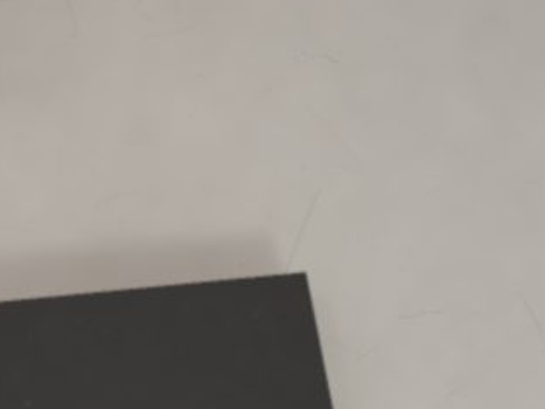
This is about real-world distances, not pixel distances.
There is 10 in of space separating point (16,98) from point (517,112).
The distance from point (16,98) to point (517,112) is 10 in.
